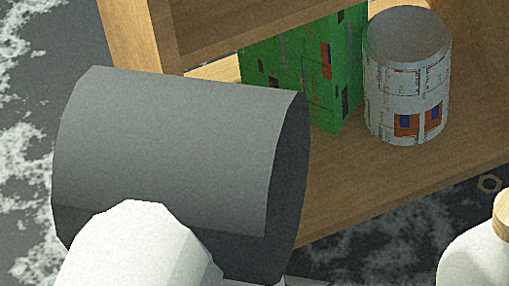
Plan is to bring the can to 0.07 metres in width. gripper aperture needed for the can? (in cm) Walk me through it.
Distance from the camera ≈ 101.6 cm
Edge pixels: (363, 75), (449, 75)
Size in the image = 449 − 363 = 86 px
Focal length ≈ 1200 px
True size = distance from the camera × size in the image / focal length = 101.6 × 86 / 1200 = 7.3 cm
